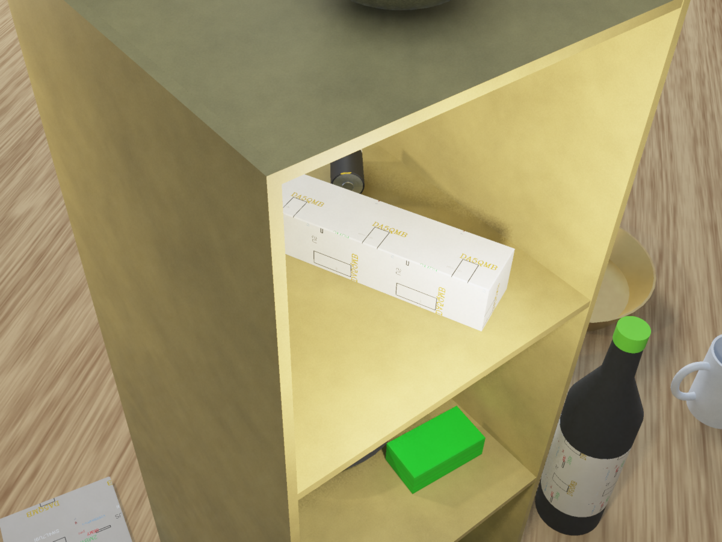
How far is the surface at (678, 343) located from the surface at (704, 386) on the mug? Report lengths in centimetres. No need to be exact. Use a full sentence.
Taking depth into account, the surface at (704, 386) on the mug and the surface at (678, 343) are 13 centimeters apart.

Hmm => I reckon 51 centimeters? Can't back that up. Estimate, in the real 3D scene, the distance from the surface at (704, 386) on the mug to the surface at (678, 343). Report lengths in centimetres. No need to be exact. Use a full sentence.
The surface at (704, 386) on the mug and the surface at (678, 343) are 13 centimeters apart.

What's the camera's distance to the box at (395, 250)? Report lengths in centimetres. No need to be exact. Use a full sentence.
Relative to the camera, the box at (395, 250) sits at a depth of 54 centimeters.

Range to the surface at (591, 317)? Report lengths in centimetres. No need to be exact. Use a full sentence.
The range from the camera to the surface at (591, 317) is 117 centimeters.

